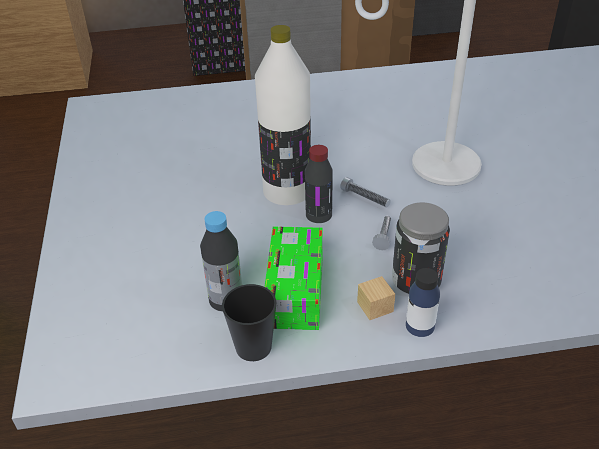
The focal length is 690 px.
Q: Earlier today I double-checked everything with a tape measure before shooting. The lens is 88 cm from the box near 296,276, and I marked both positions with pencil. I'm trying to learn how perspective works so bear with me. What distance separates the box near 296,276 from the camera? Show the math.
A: Depth ~ 88.0 cm (as stated)
There's nothing to calculate: the depth is 88.0 cm.
